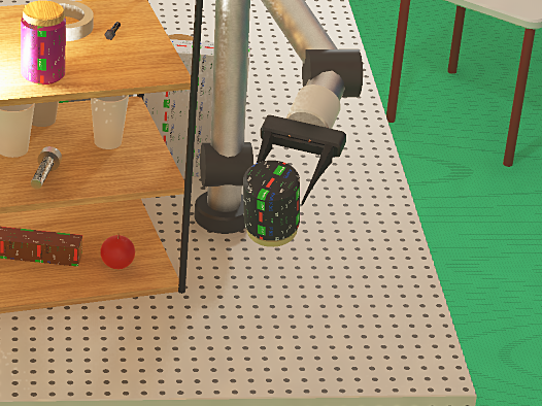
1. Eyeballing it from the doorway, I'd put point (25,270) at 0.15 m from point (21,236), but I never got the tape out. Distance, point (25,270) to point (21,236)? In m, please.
About 0.06 m apart.
